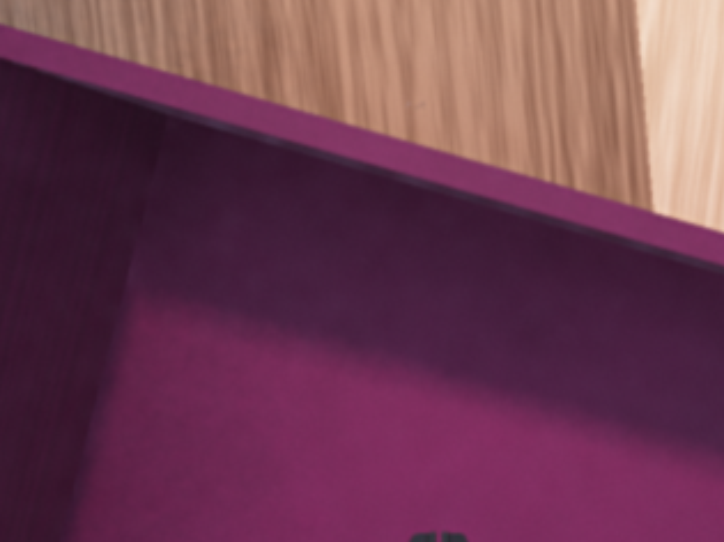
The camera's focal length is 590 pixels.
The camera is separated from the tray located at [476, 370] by 11.9 cm.
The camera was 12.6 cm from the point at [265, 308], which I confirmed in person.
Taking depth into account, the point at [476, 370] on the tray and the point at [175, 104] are 7.5 cm apart.
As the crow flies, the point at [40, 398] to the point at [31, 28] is 7.5 cm.
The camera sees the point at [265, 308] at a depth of 12.6 cm.
